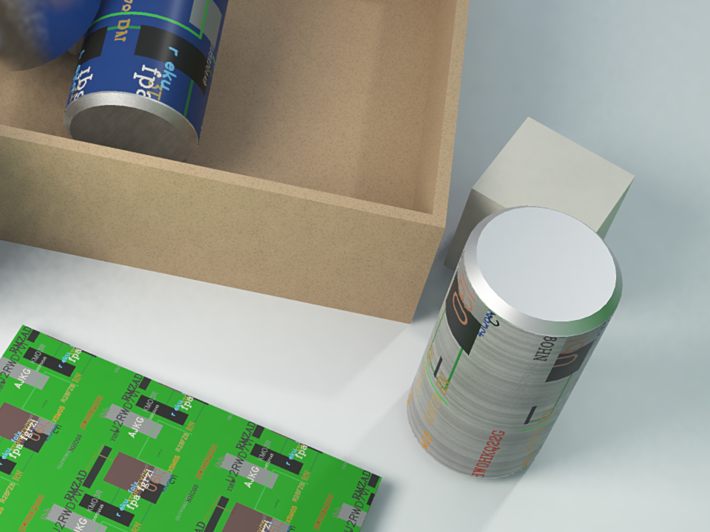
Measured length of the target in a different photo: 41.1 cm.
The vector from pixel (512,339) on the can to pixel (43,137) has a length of 22.8 cm.
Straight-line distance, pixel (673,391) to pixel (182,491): 24.9 cm.
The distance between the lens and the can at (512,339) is 61.3 cm.
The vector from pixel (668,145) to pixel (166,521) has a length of 36.9 cm.
